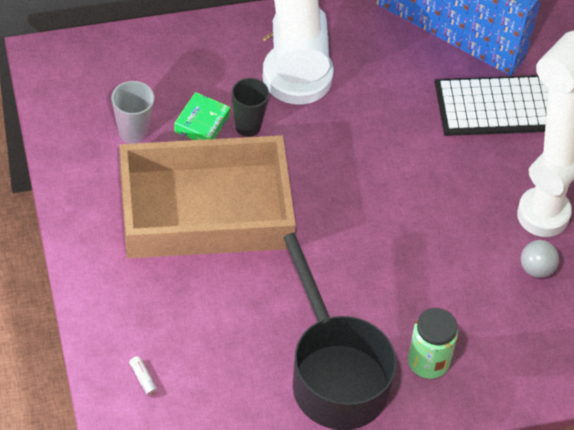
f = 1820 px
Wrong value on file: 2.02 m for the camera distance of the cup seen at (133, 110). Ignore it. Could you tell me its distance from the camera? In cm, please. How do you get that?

True size ≈ 6.7 cm
Edge pixels: (114, 112), (151, 112)
Size in the image = 151 - 114 = 37 px
Depth = focal length * true size / size in the image = 1820 * 6.7 / 37 = 329.6 cm
